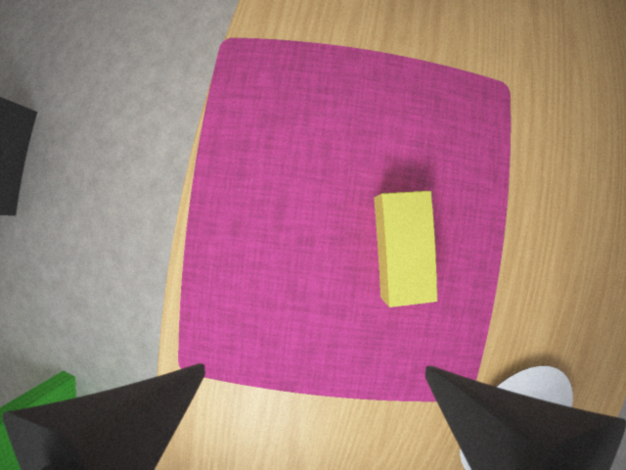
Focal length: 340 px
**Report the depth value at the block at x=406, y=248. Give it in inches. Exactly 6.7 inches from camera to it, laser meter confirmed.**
6.7 inches

